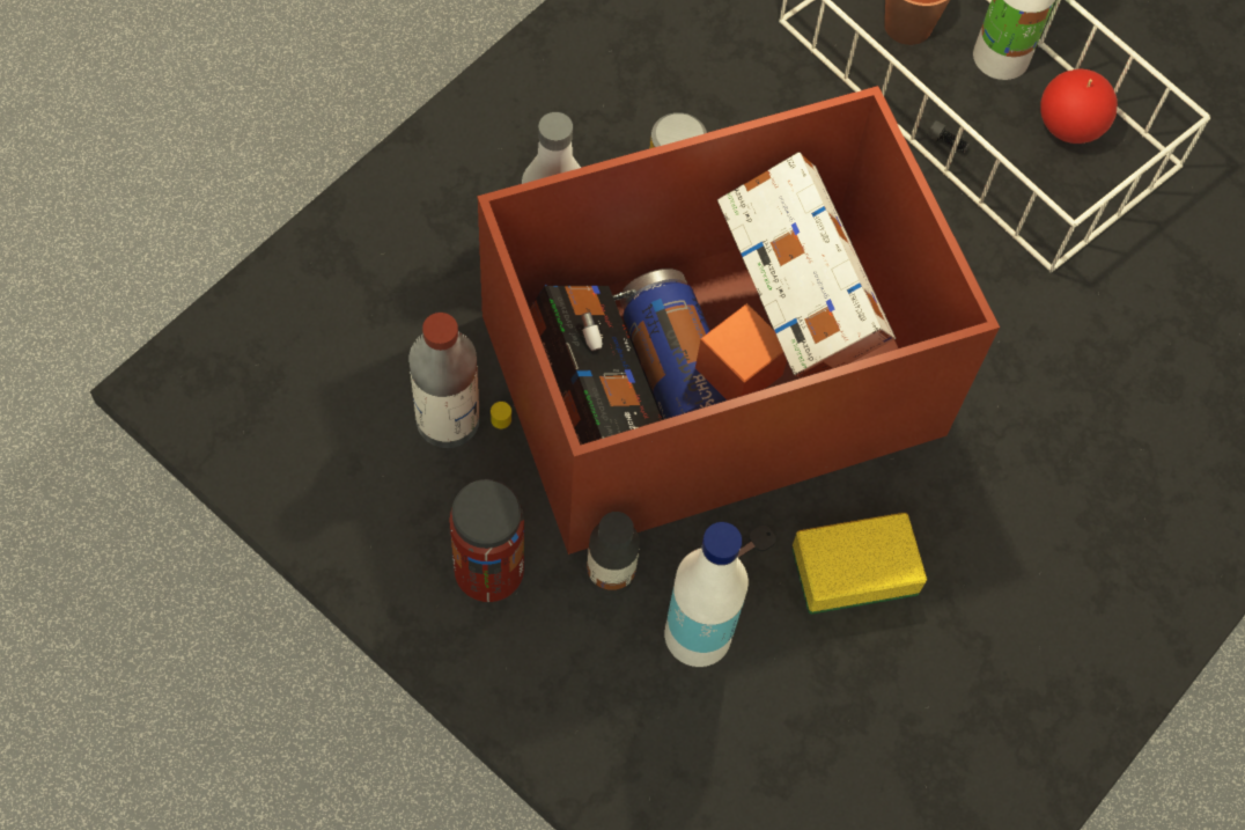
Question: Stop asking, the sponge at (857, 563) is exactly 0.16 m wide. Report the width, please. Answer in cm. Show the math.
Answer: Physical size ≈ 16.0 cm (from the question)
There's nothing to calculate: the width is 16.0 cm.
